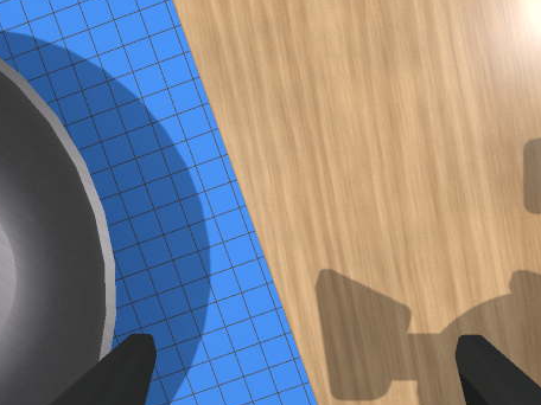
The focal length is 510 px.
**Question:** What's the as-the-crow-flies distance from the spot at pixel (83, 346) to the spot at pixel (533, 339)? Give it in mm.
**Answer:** About 162 mm.

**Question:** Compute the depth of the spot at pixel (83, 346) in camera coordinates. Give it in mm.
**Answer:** About 173 mm.

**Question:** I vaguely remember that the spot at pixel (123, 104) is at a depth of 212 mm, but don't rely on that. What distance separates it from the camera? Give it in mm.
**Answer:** About 196 mm.

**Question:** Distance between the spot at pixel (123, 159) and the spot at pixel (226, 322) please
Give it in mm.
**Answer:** About 73 mm.

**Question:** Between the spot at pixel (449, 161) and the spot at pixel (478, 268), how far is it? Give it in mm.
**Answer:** About 42 mm.

